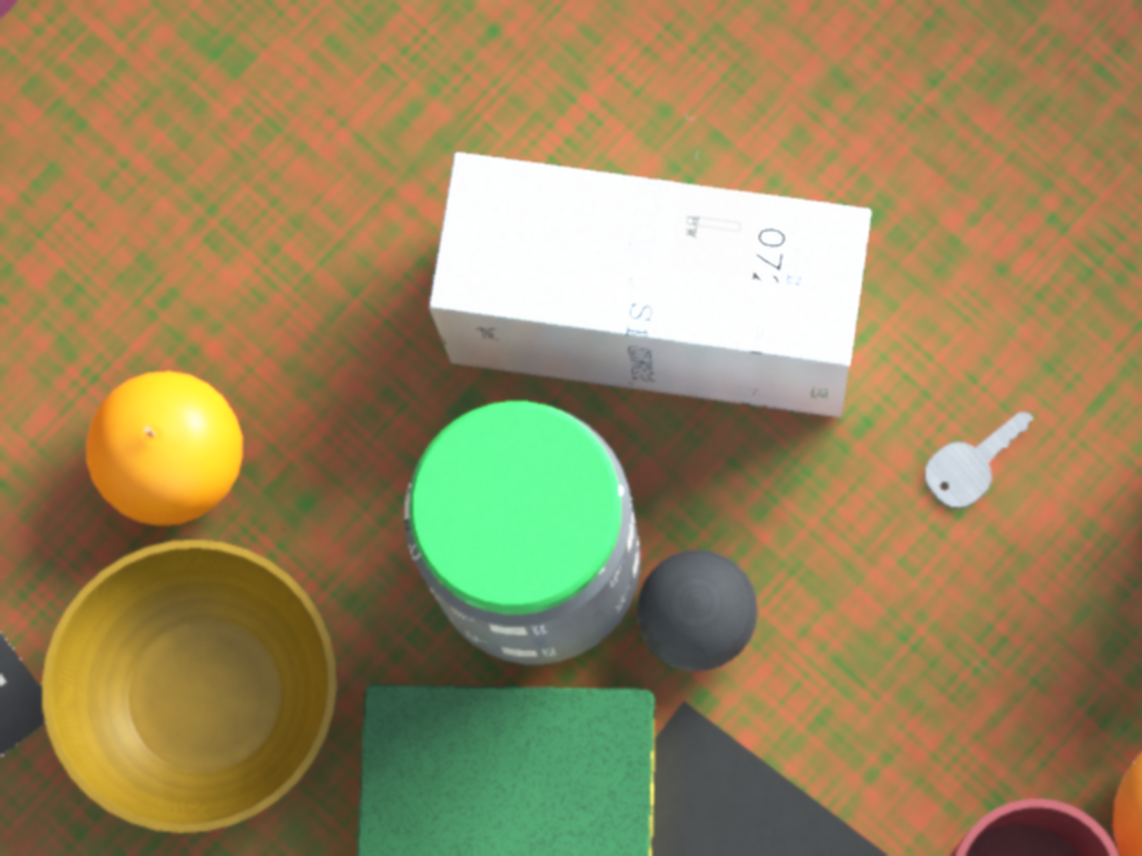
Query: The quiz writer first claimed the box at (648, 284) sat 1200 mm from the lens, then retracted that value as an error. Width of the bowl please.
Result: 113 mm.
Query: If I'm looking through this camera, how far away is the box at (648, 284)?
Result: 1249 mm.
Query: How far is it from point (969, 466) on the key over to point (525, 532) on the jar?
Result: 224 mm.
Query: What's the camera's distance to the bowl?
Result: 1313 mm.
